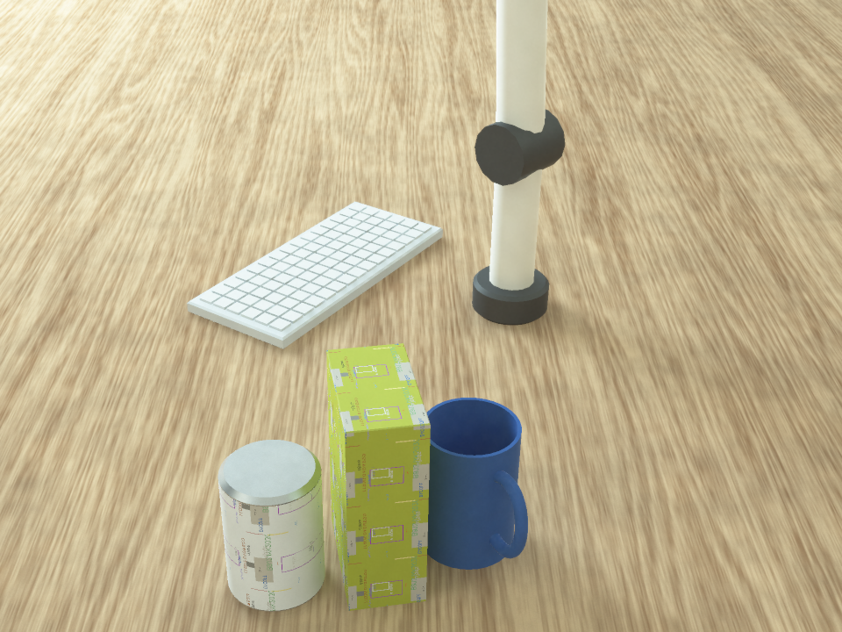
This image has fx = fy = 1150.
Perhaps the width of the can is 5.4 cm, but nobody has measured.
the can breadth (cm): 7.2
